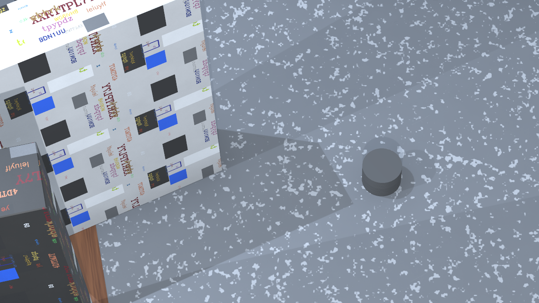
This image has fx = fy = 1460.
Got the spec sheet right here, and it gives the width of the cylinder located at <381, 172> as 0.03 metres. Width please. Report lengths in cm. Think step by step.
True size = 3.0 cm (given)
No estimate is needed, so the answer is 3.0 cm.
